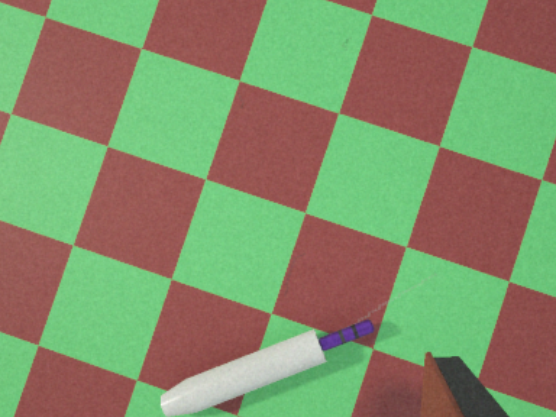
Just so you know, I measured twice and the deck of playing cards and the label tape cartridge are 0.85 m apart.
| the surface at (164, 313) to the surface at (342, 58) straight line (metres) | 0.081 |
